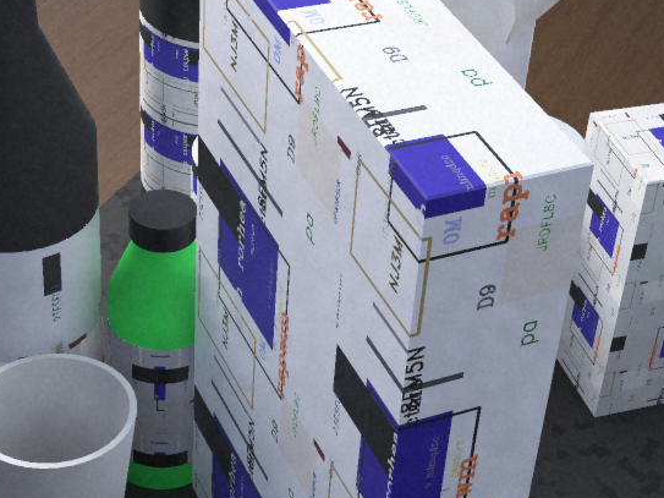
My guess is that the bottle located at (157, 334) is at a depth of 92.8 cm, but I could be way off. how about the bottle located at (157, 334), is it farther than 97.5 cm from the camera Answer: No.
